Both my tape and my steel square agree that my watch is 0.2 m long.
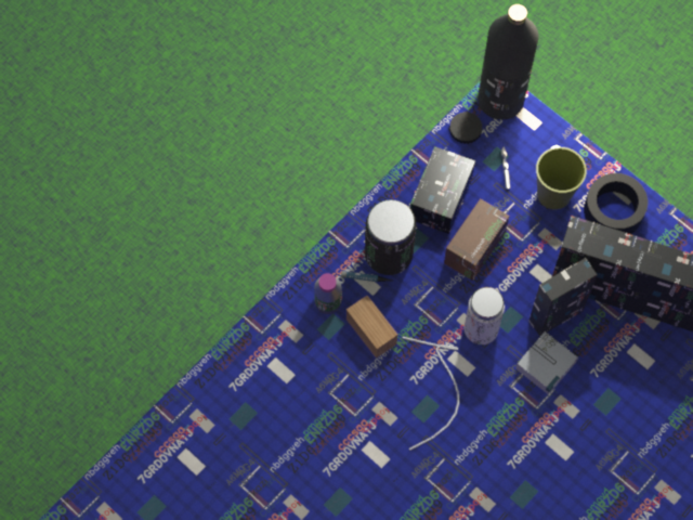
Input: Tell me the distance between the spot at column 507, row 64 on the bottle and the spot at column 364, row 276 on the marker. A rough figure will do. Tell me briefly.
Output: The distance is about 0.4 m.
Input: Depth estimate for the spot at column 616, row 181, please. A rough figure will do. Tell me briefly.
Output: Roughly 3 m.
